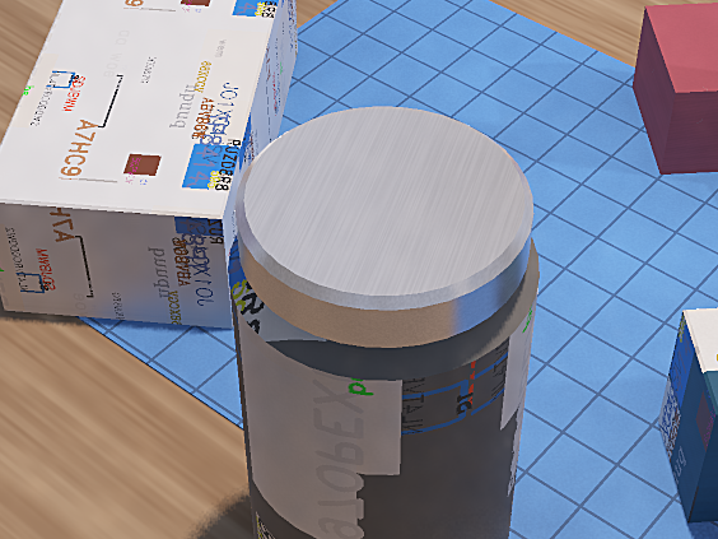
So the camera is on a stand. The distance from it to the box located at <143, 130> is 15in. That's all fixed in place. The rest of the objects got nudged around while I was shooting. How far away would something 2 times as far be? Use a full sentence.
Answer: It works out to 30in.
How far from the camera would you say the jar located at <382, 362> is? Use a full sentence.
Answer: The scene depth at the jar located at <382, 362> is 10.1in.
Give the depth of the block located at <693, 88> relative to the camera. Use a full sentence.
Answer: The depth of the block located at <693, 88> is 16.1in.
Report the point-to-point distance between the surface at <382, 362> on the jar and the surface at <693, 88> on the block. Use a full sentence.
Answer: In the real scene, the surface at <382, 362> on the jar and the surface at <693, 88> on the block are separated by 7.4in, point to point.
